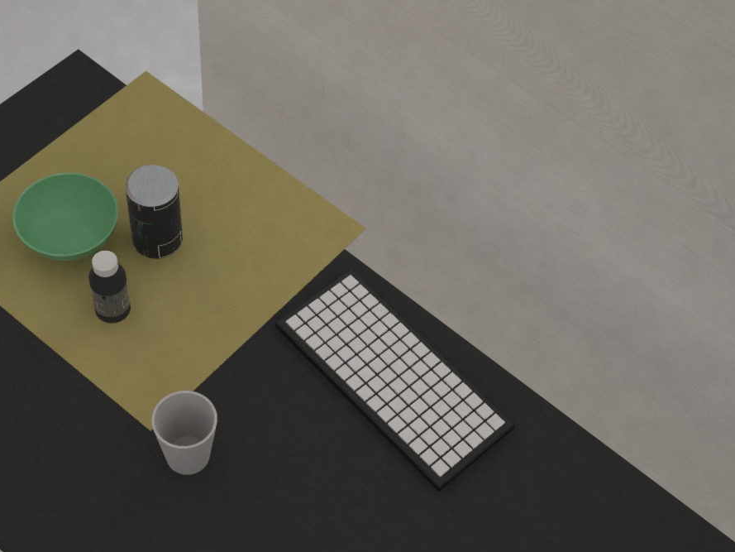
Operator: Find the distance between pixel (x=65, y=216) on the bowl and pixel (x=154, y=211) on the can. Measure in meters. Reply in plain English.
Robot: Close to 0.18 m.
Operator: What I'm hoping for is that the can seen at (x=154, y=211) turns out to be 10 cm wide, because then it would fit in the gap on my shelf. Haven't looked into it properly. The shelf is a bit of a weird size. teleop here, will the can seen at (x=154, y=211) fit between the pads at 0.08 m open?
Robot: Yes
